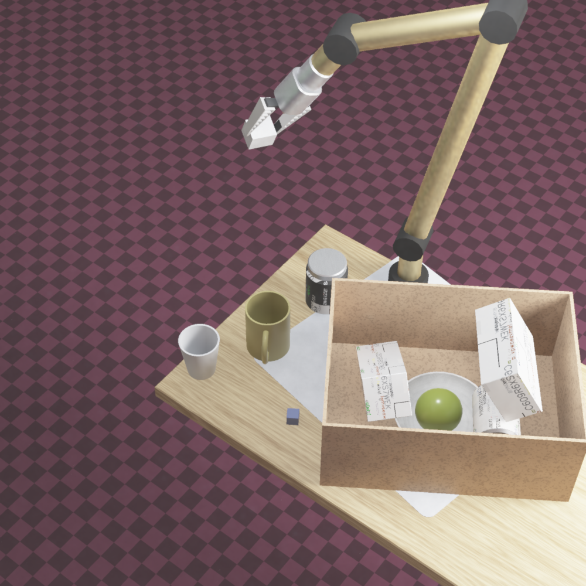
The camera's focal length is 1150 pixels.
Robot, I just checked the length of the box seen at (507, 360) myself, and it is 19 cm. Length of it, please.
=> 19 cm
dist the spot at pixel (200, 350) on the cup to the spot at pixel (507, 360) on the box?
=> 56 cm
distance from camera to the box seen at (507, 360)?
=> 174 cm
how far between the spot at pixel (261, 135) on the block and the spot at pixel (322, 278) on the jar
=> 27 cm
